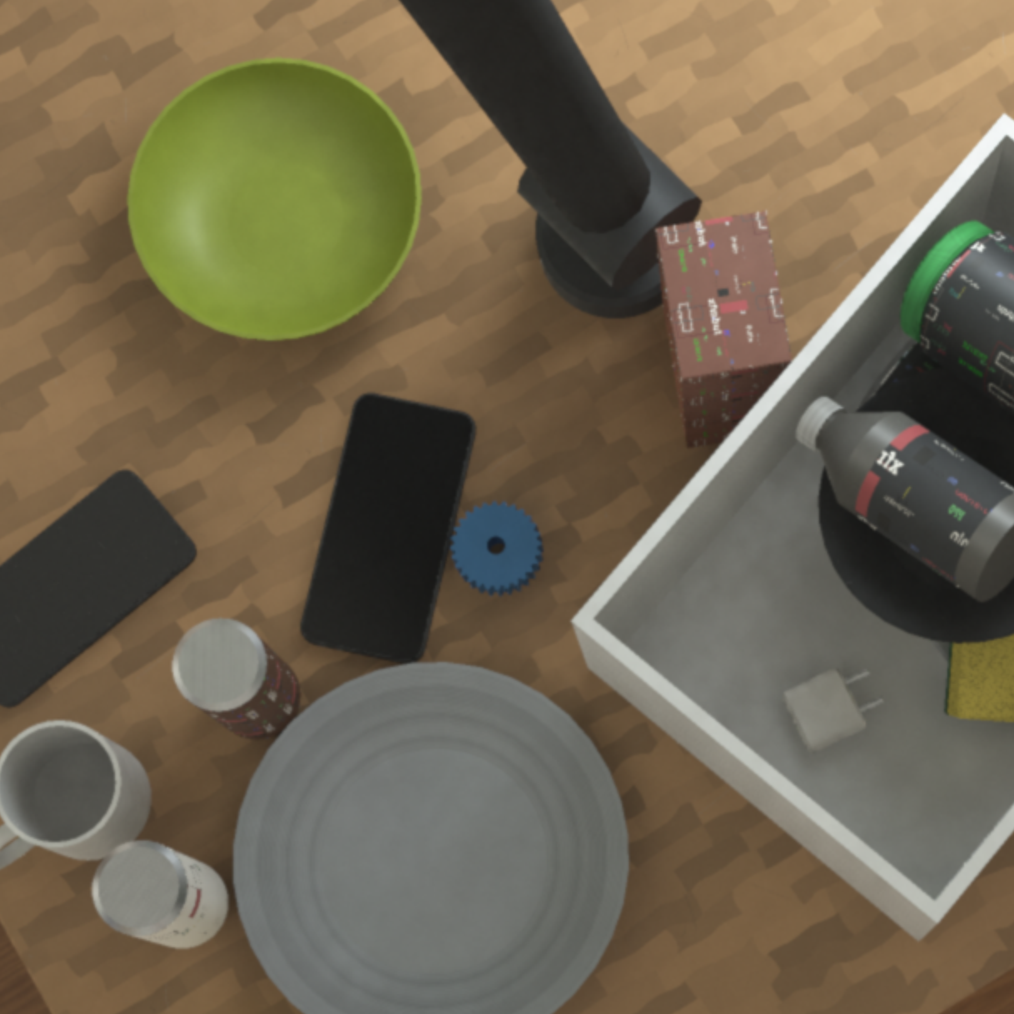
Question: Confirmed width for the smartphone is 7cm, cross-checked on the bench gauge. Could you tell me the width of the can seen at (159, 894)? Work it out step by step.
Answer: Depth ≈ 158.2 cm
Opposite edges: (142, 937), (178, 853)
Apparent size = √((178 − 142)² + (937 − 853)²) = 91 px
Focal length ≈ 2850 px
Real size = depth × apparent size / focal length = 158.2 × 91 / 2850 = 5.1 cm
